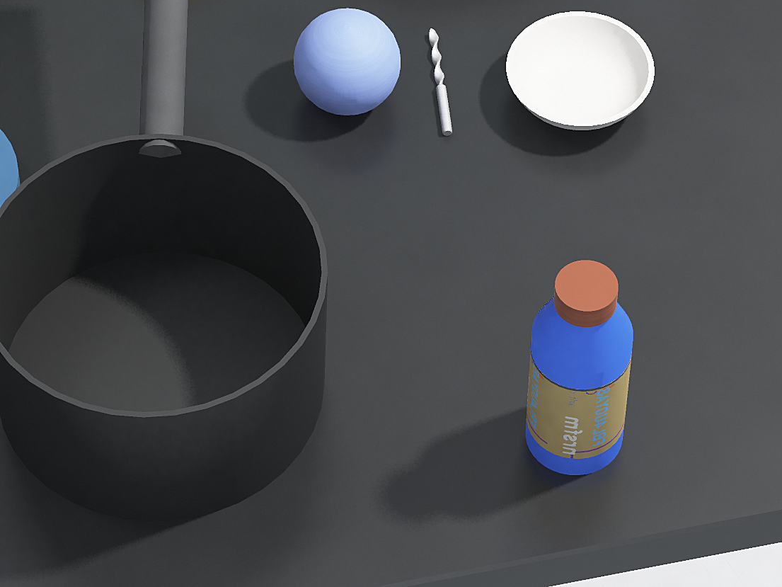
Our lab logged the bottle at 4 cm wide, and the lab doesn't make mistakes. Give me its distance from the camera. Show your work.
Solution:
Physical size = 4.0 cm (given)
Endpoints: (530, 363), (629, 372)
Apparent size = √((629 - 530)² + (372 - 363)²) = 99 px
Focal length ≈ 3560 px
Depth = focal length · physical size / apparent size = 3560 · 4.0 / 99 = 143.8 cm
